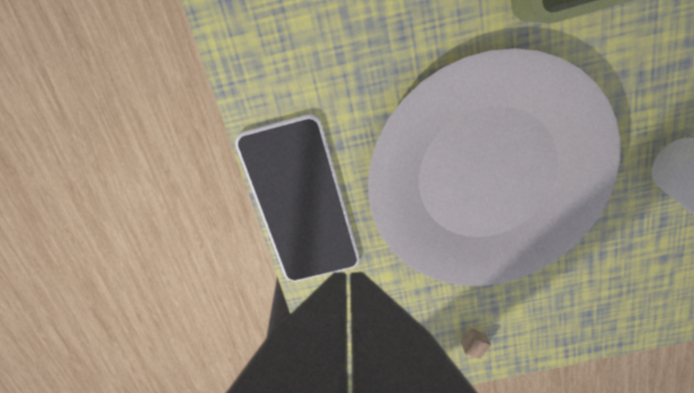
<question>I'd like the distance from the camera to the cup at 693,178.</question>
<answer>347 mm</answer>
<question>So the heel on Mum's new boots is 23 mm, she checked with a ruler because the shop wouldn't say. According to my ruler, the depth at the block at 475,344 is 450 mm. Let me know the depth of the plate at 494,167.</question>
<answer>386 mm</answer>
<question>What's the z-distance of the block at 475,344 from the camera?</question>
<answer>450 mm</answer>
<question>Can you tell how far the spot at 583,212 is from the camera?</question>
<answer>398 mm</answer>
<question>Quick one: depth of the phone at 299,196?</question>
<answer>384 mm</answer>
